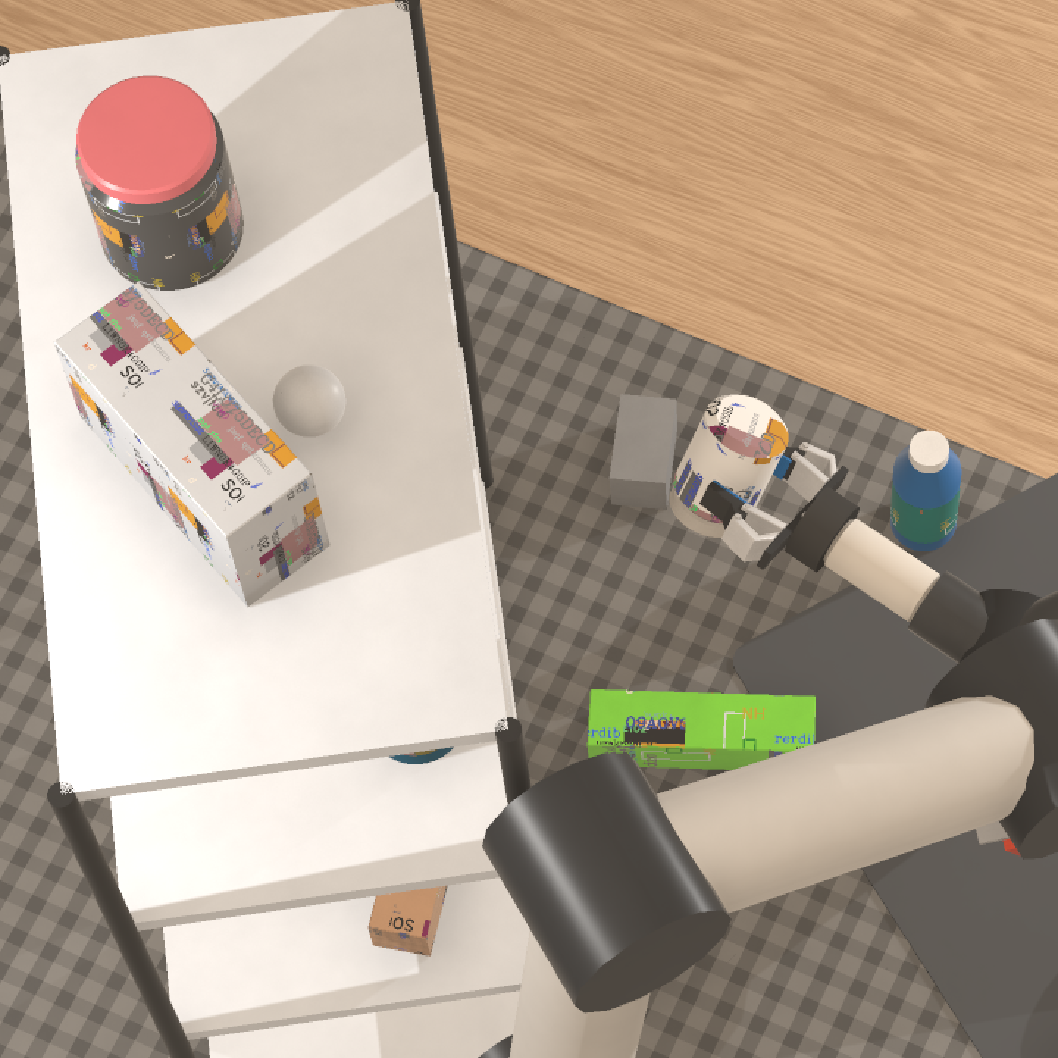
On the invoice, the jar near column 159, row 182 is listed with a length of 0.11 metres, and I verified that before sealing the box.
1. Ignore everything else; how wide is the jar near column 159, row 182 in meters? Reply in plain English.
For the jar near column 159, row 182, the width is 0.07 metres.
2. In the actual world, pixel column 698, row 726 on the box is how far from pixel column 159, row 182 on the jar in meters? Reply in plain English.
The segment joining pixel column 698, row 726 on the box and pixel column 159, row 182 on the jar has a length of 0.68 metres.
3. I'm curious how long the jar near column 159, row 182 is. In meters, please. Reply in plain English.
The longest visible dimension of the jar near column 159, row 182 is 0.11 metres.
